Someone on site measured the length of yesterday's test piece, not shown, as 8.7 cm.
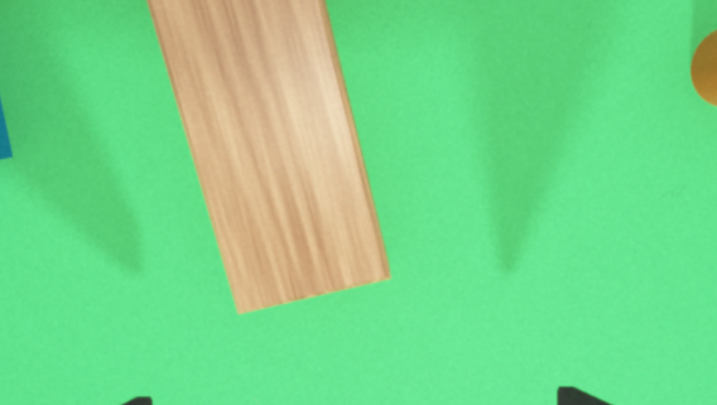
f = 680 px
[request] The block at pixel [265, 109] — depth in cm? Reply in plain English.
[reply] The range from the camera to the block at pixel [265, 109] is 16.7 cm.
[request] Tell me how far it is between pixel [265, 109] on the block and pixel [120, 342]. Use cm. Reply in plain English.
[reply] The 3D distance between pixel [265, 109] on the block and pixel [120, 342] comes to 8.6 cm.
